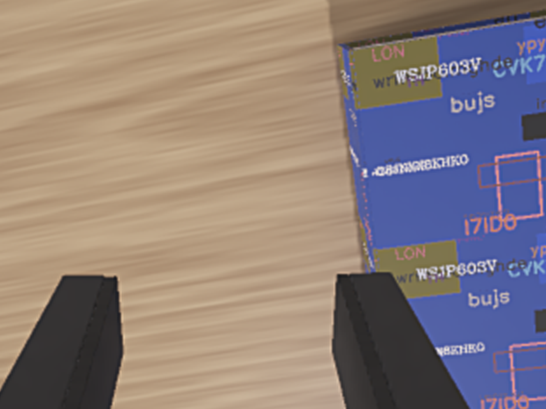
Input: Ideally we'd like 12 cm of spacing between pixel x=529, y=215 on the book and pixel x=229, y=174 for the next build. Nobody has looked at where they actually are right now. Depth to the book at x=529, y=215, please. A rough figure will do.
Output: 20 cm
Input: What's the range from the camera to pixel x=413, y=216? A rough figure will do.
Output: 20 cm
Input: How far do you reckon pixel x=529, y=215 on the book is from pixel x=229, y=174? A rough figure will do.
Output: 10 cm
